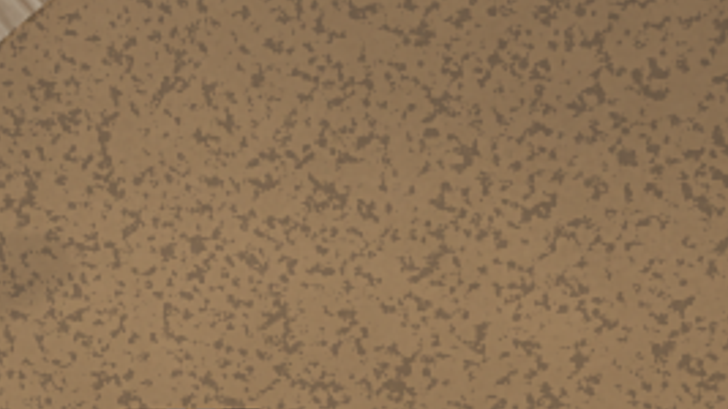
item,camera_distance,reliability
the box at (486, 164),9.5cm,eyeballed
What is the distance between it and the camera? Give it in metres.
0.143

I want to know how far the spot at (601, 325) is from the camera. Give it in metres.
0.146

